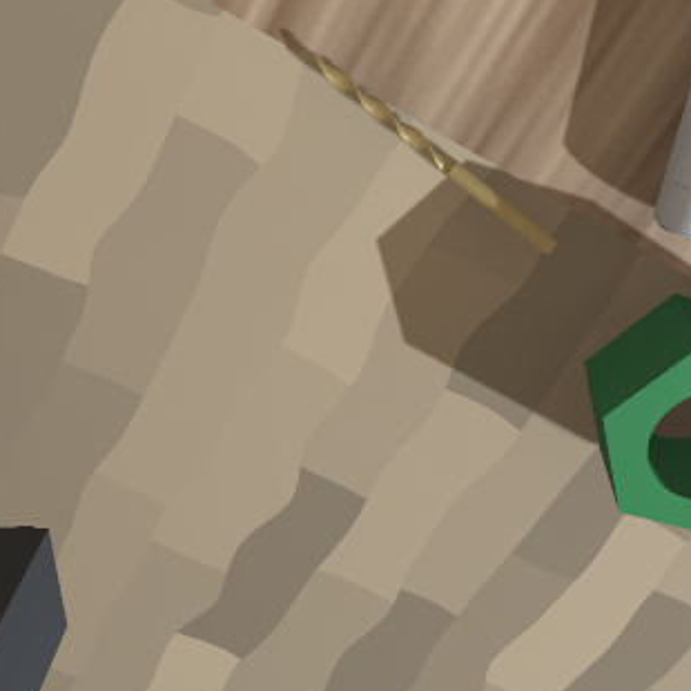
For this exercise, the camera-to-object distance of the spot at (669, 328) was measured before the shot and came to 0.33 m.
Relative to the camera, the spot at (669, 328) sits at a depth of 0.33 m.
